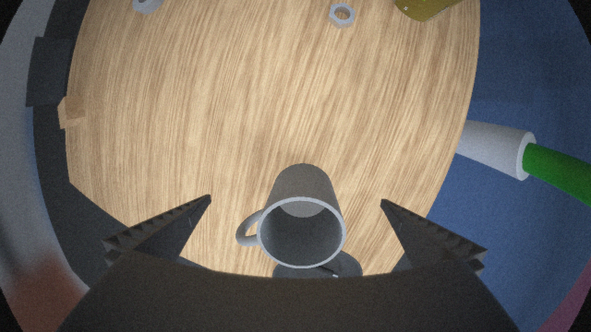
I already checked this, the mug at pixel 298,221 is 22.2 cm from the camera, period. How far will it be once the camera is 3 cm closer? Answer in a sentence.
It works out to 19.2 cm.
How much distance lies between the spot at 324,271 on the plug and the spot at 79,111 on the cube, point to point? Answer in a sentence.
I get 50.2 cm.
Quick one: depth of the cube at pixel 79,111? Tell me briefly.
19.7 cm from the camera.
